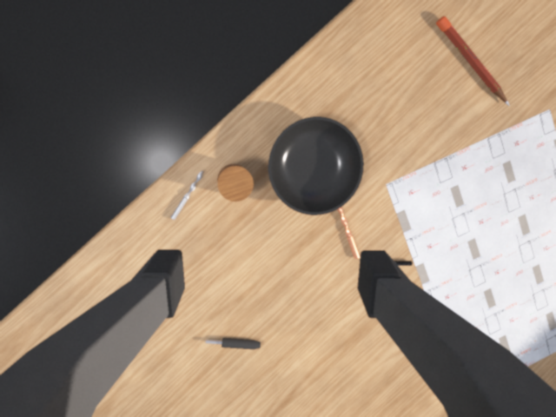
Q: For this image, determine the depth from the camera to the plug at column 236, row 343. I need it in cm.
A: Roughly 41.3 cm.
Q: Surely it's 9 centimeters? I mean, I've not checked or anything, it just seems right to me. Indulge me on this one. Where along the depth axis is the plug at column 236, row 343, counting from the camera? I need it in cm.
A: Roughly 41.3 cm.
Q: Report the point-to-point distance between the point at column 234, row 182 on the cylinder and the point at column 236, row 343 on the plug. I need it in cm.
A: Roughly 17.9 cm.
